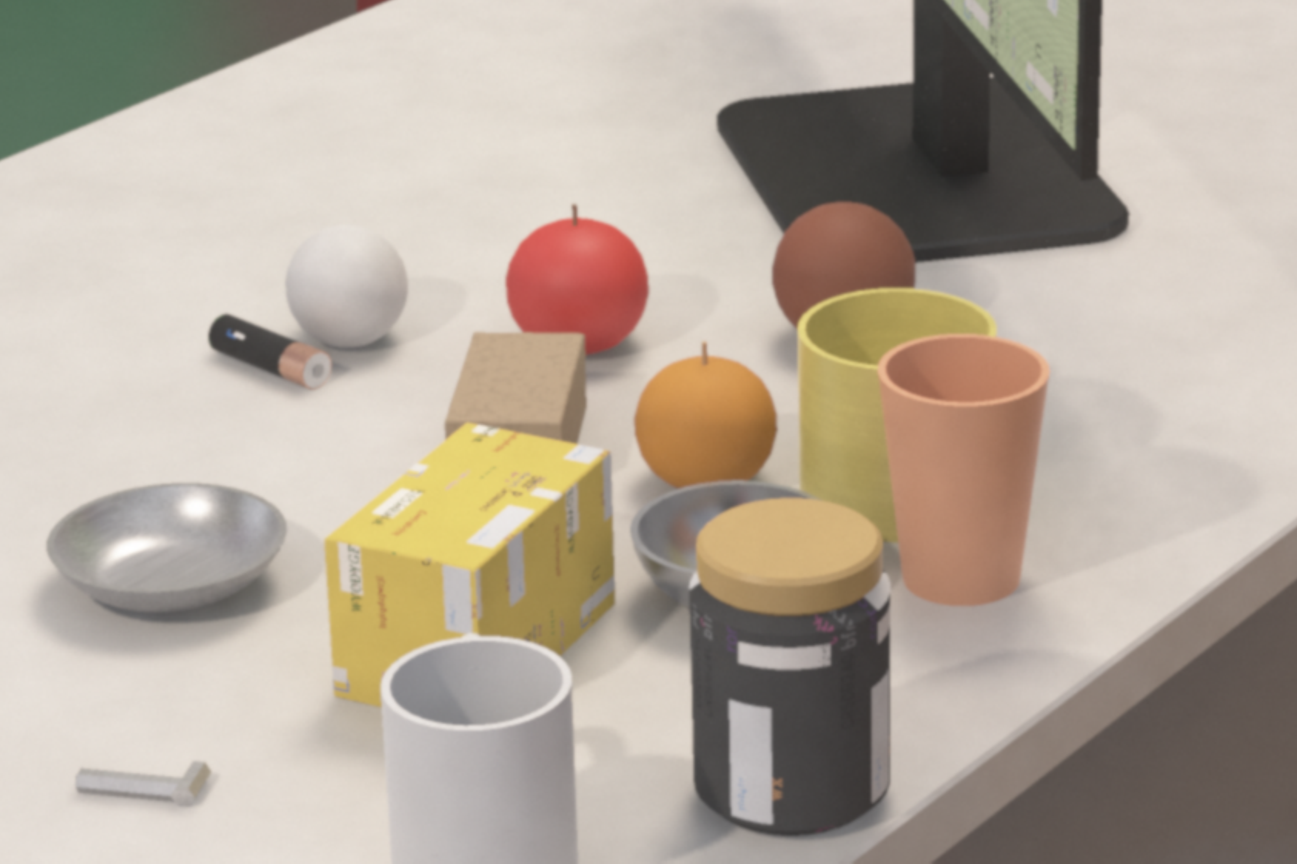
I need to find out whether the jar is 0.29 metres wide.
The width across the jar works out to 0.07 metres.
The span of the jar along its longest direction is 0.12 metres.
